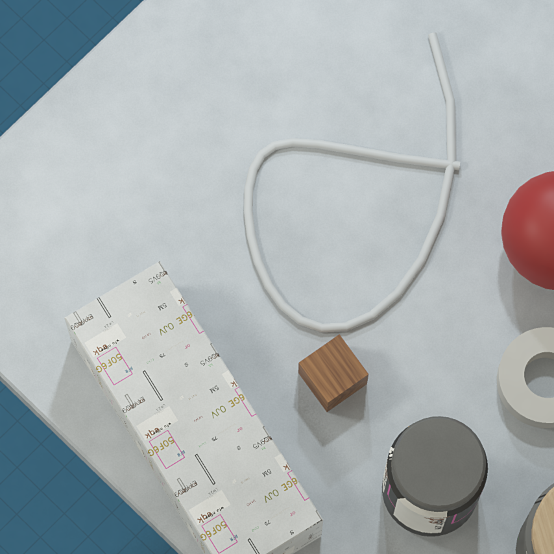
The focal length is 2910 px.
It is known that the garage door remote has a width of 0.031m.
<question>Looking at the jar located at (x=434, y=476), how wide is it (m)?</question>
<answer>0.06m</answer>
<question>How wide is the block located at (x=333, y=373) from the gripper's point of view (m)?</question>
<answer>0.04m</answer>
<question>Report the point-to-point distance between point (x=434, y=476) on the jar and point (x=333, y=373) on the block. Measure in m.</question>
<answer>0.13m</answer>
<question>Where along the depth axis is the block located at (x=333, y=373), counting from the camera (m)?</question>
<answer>1.95m</answer>
